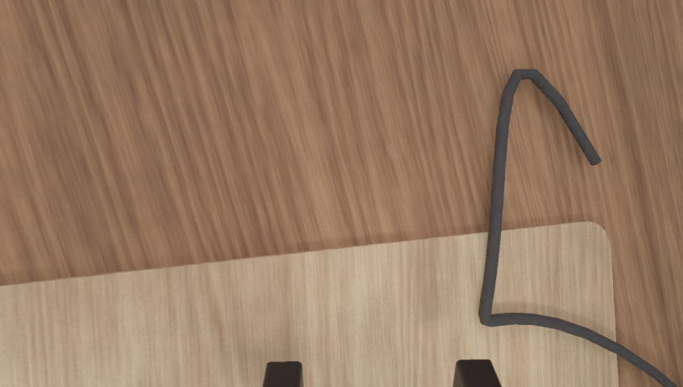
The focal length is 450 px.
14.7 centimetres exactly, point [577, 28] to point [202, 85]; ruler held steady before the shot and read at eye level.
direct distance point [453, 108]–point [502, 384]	9.7 centimetres
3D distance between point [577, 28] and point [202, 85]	14.7 centimetres
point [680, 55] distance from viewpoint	20.3 centimetres
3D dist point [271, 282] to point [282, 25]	7.4 centimetres
